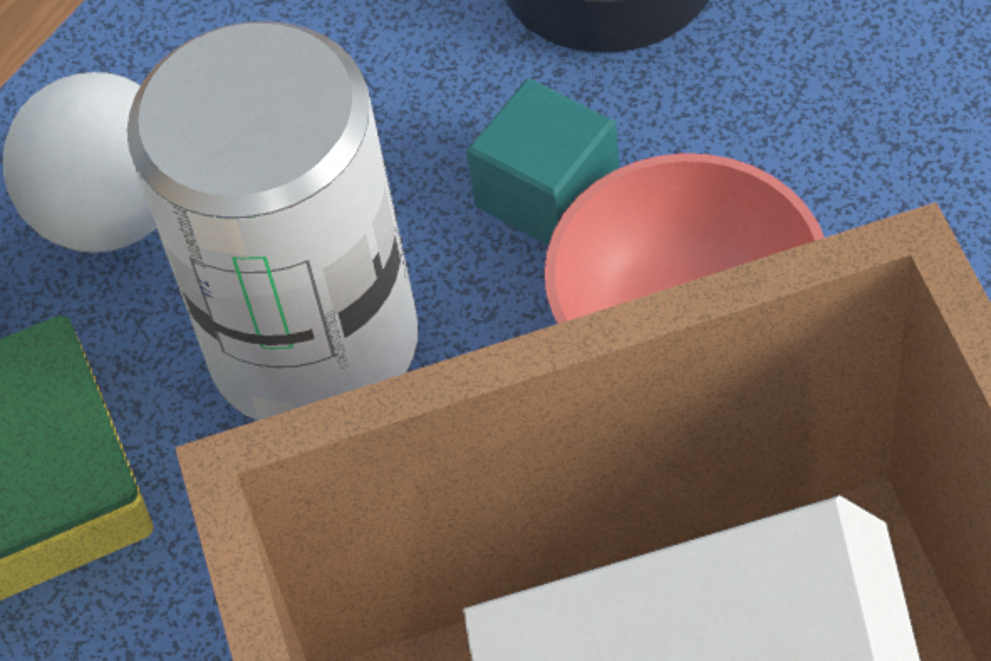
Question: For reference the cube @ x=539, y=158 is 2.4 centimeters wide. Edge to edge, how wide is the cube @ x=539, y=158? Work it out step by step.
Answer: Real span = 2.4 cm (as stated)
No estimate is needed, so the answer is 2.4 cm.
